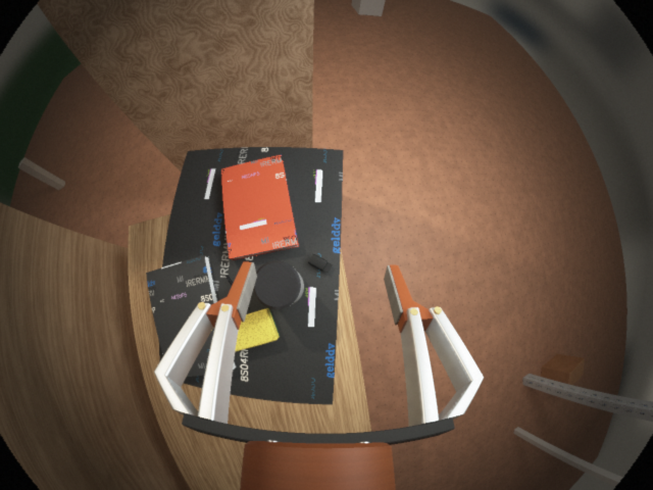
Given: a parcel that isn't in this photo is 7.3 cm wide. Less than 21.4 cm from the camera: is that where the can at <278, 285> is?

No

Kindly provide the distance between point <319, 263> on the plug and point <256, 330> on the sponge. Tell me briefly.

I'd say 17.3 cm.

